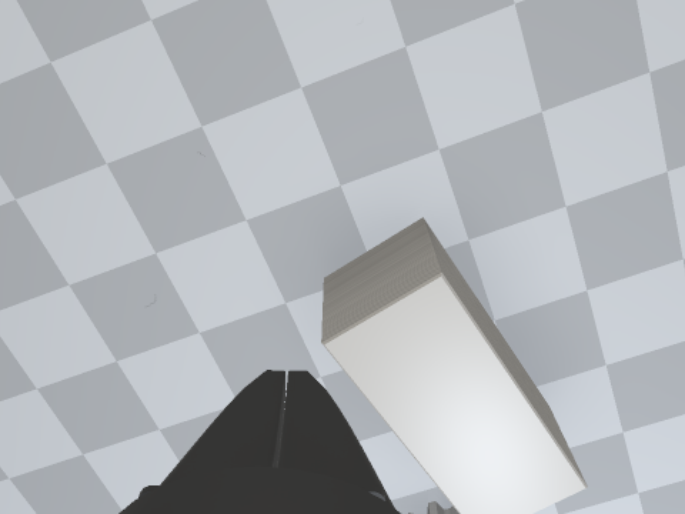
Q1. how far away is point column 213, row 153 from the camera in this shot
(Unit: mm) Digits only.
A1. 252

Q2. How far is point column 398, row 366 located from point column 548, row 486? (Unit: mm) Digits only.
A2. 82

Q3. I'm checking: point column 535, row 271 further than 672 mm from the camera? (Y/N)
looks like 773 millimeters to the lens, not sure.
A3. N

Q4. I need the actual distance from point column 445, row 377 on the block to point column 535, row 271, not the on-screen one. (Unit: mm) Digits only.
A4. 71

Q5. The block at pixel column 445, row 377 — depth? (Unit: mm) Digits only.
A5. 233

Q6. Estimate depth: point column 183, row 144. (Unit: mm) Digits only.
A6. 251

